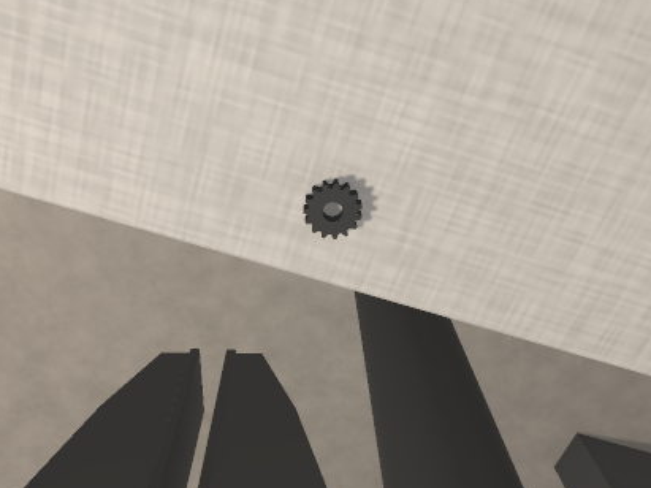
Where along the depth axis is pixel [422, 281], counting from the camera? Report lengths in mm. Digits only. 270
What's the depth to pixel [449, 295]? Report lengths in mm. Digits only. 273
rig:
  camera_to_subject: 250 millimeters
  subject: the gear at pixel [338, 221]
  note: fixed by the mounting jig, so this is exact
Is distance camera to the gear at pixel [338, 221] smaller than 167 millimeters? no
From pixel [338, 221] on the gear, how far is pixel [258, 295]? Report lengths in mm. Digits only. 889
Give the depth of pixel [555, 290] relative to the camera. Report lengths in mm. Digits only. 276
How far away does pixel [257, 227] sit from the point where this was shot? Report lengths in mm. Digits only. 258
